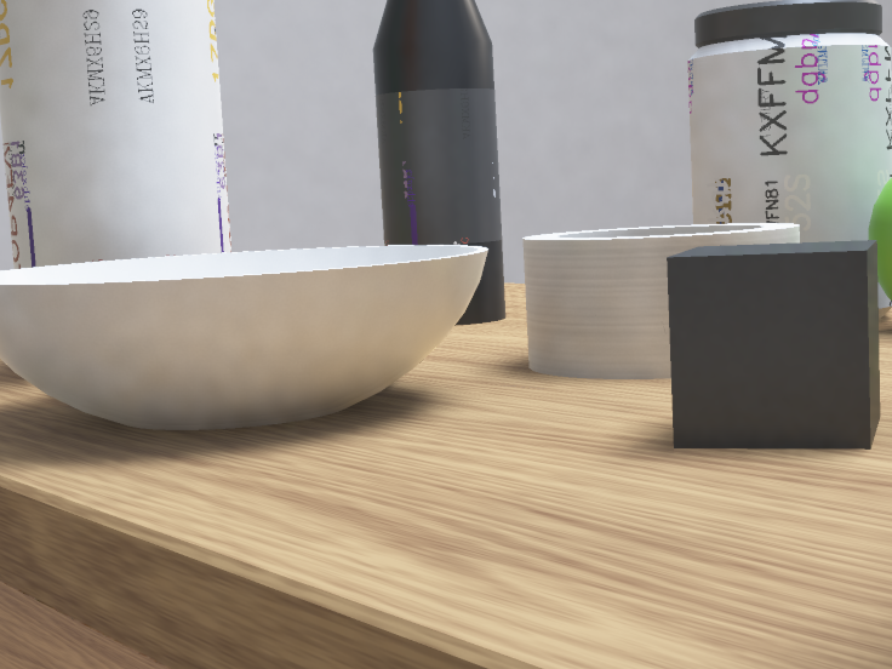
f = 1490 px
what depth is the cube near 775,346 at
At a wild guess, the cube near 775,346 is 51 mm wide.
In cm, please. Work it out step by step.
Actual size ≈ 5.0 cm
Edge pixels: (670, 349), (877, 344)
Size in the image = sqrt((877 - 670)^2 + (349 - 344)^2) = 207 px
Depth = focal length * actual size / size in the image = 1490 * 5.0 / 207 = 36.0 cm
